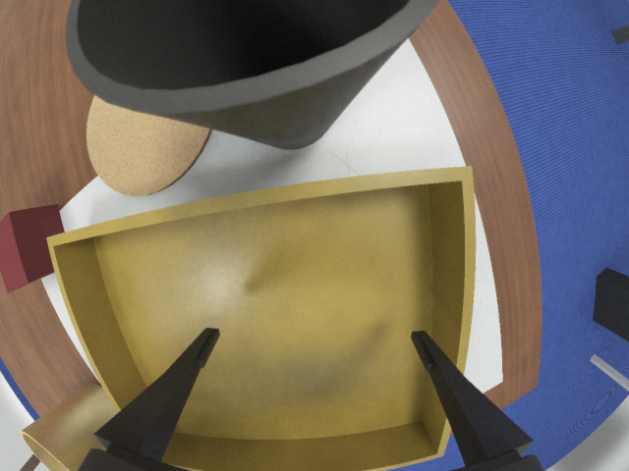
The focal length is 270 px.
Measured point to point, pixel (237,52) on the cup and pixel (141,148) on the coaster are 8 cm apart.
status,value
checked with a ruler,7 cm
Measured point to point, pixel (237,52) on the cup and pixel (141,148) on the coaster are 7 cm apart.
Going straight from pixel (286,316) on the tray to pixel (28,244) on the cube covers 15 cm.
